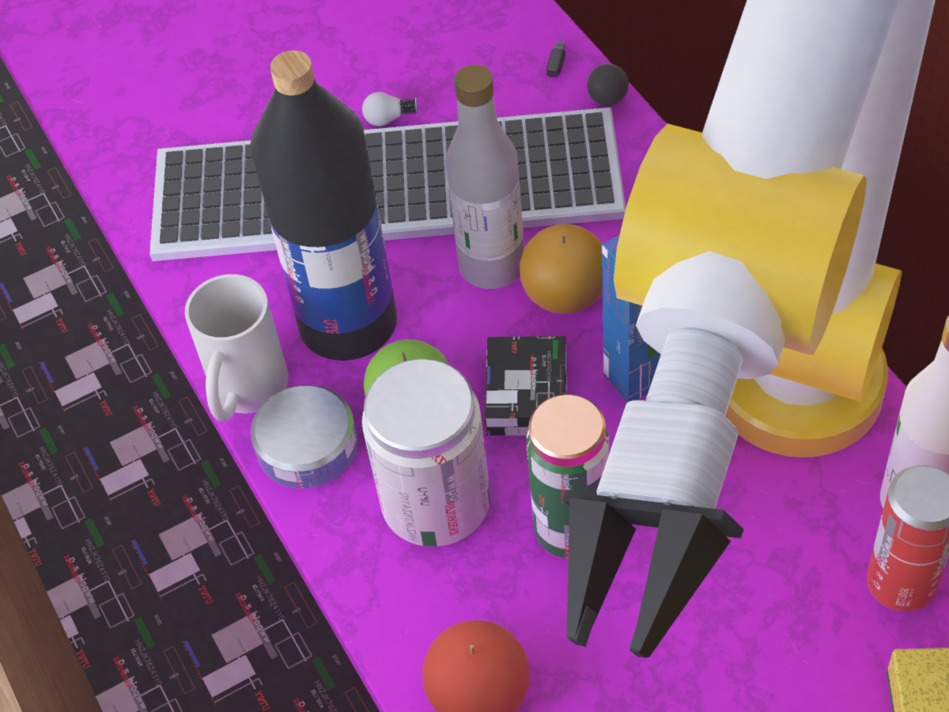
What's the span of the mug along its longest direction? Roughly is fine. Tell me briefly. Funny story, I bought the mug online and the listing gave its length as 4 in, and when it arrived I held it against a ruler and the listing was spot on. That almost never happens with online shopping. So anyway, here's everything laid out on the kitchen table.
The stated value is 4 in.
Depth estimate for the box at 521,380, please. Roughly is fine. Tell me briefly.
It's 45 in away.
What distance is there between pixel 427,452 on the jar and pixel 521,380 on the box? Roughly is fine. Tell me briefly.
It comes to 6 in.
